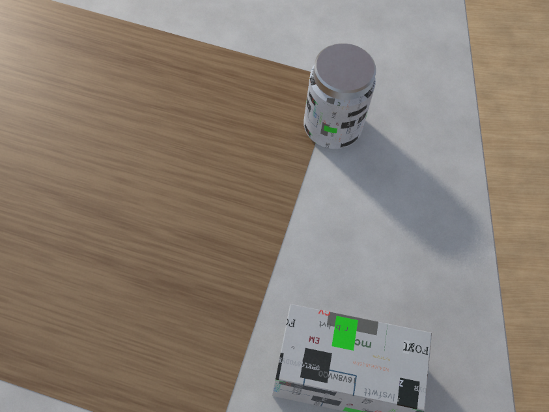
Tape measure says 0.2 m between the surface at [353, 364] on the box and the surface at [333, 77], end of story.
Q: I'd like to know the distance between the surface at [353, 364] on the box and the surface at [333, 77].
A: 0.2 m
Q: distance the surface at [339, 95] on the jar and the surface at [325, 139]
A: ~0.058 m
